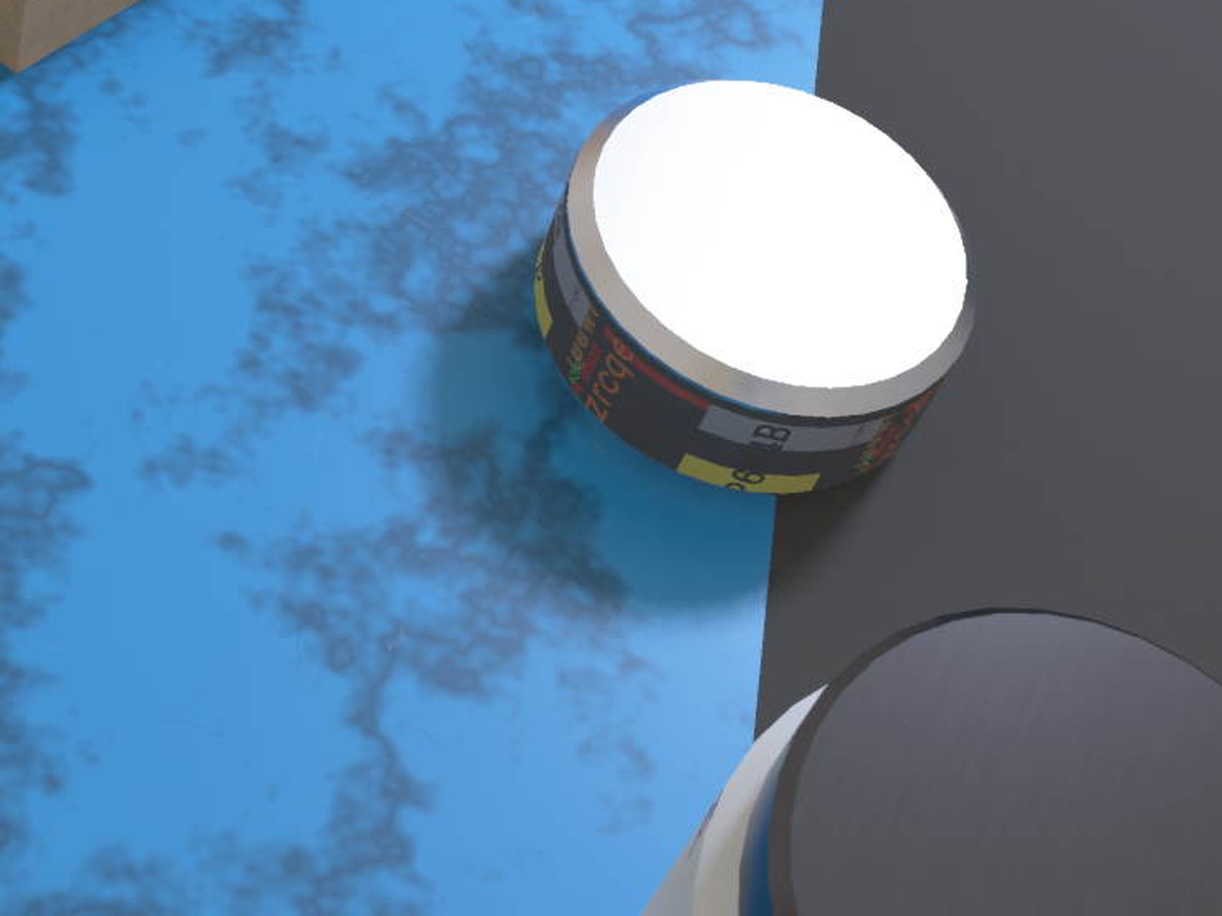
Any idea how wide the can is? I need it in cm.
8.2 centimeters
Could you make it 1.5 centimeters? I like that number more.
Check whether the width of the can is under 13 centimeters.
Yes
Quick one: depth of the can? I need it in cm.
45.2 centimeters
